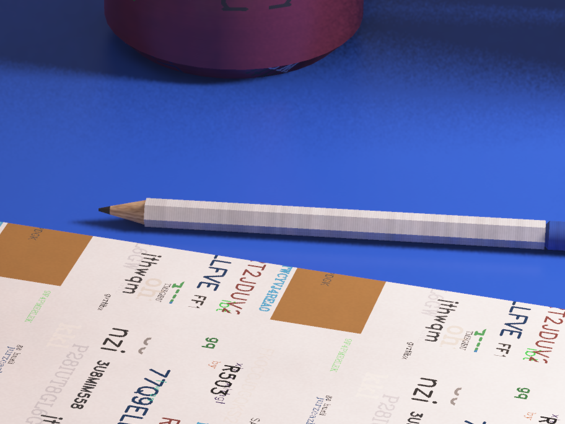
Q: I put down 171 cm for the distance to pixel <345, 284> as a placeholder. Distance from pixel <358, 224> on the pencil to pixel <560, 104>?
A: 9.9 cm
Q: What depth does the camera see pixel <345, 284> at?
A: 82.6 cm
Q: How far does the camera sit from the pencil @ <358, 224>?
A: 84.2 cm
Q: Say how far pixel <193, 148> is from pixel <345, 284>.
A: 8.2 cm
